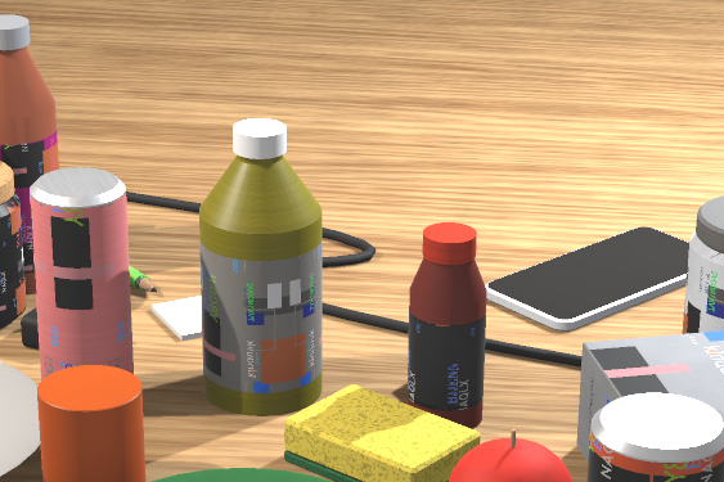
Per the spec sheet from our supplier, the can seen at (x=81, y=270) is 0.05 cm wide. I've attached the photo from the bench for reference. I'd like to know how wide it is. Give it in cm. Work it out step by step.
0.05 cm can't be right, so I'll go by the picture.
Distance from the camera: about 131.9 cm
Endpoints: (35, 275), (129, 269)
Span in pixels = sqrt((129 - 35)^2 + (275 - 269)^2) = 94 px
Focal length: about 2360 px
Physical span = distance from the camera * span in pixels / focal length = 131.9 * 94 / 2360 = 5.3 cm
